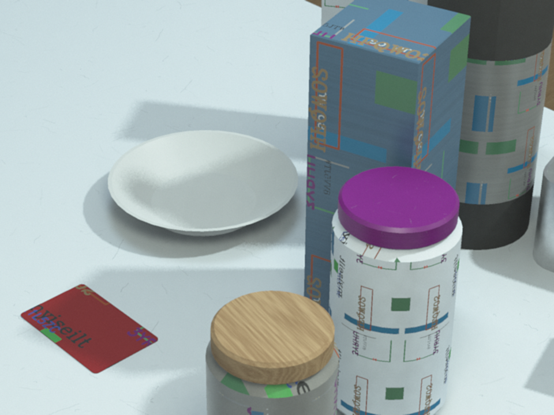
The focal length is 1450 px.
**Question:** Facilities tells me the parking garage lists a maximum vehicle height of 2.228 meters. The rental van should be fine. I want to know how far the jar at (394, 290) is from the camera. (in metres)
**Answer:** Approximately 0.834 meters.

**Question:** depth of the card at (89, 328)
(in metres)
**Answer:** Close to 0.979 meters.

